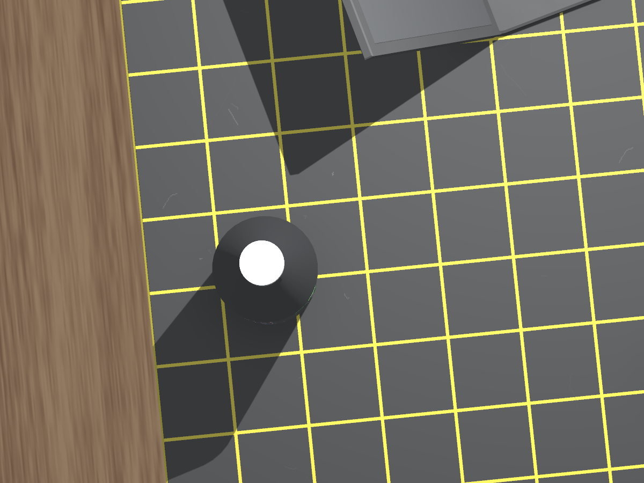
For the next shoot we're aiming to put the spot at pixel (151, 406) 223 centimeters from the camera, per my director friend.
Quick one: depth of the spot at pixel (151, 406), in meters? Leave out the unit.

2.67

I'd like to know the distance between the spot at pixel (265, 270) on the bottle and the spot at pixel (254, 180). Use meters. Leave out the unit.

0.31

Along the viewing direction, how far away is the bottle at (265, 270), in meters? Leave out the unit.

1.54

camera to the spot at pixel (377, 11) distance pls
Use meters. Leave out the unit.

1.68

